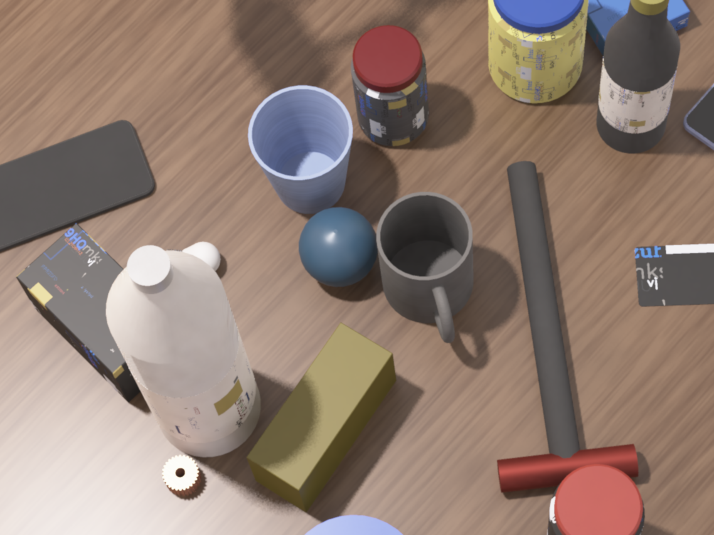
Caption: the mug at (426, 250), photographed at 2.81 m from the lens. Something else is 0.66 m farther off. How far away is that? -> That comes to 3.47 m.
